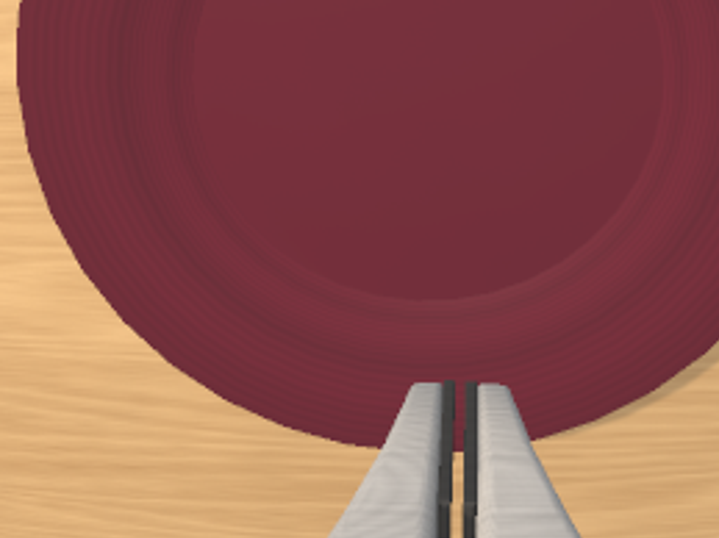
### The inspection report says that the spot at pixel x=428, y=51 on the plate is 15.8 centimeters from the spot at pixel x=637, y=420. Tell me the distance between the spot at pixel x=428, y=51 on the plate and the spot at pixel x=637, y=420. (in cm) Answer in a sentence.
The segment joining the spot at pixel x=428, y=51 on the plate and the spot at pixel x=637, y=420 has a length of 15.8 centimeters.

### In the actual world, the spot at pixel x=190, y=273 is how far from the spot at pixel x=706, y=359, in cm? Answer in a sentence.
The segment joining the spot at pixel x=190, y=273 and the spot at pixel x=706, y=359 has a length of 18.2 centimeters.

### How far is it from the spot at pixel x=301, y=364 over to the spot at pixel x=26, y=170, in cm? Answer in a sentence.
As the crow flies, the spot at pixel x=301, y=364 to the spot at pixel x=26, y=170 is 11.5 centimeters.

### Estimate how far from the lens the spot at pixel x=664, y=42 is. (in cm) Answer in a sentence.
The z-distance from the camera to the spot at pixel x=664, y=42 is 29 centimeters.

